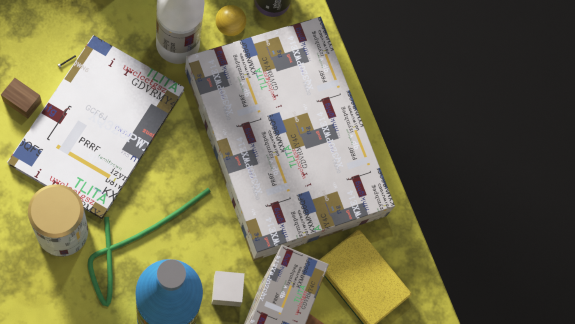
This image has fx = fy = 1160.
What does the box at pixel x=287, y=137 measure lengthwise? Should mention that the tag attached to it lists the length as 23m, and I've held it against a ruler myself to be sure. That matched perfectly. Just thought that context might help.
About 0.28m, going by the photo. Is 23m a typo?

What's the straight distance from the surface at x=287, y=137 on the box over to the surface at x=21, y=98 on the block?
It comes to 0.35m.

